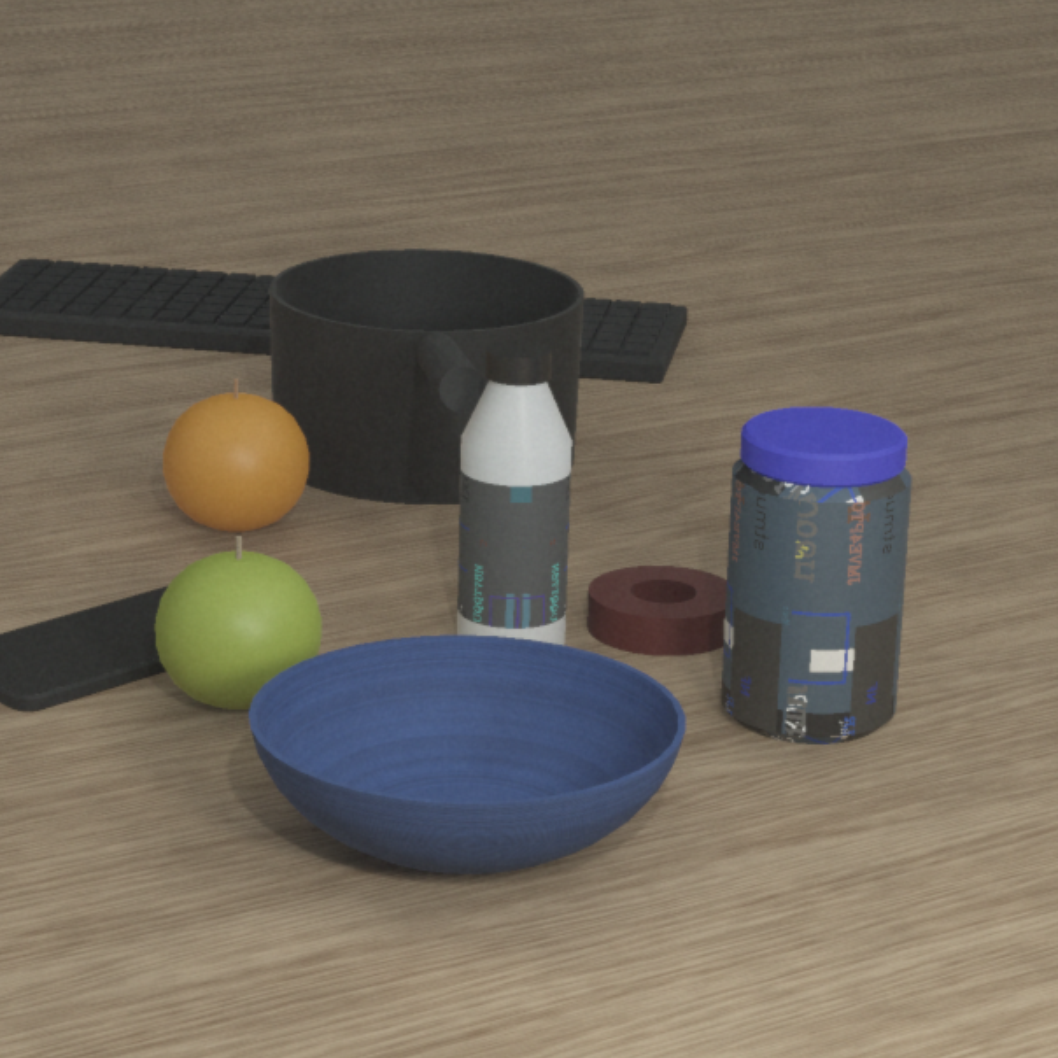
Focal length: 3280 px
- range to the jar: 141 cm
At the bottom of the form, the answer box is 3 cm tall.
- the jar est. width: 8 cm
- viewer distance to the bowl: 140 cm
